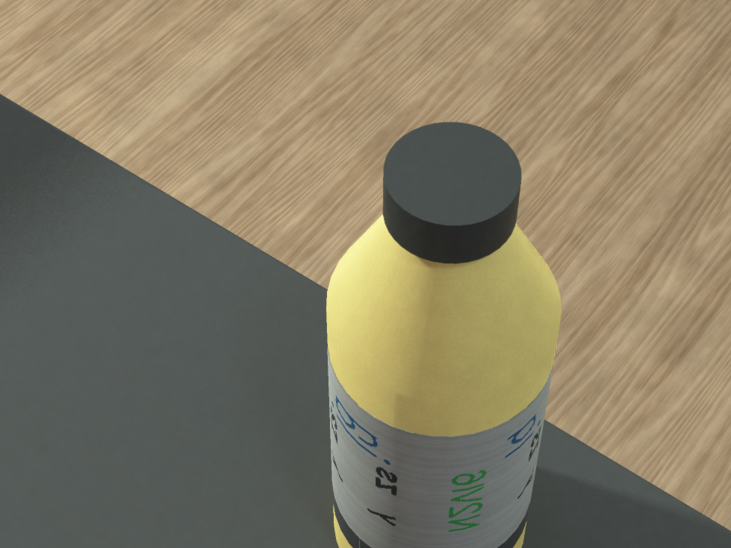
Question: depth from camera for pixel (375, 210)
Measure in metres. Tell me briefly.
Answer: 1.743 m.

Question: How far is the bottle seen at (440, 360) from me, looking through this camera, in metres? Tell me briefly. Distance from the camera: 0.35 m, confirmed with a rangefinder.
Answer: 0.35 m.

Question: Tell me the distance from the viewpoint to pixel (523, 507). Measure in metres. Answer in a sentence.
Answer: It's 0.422 m away.

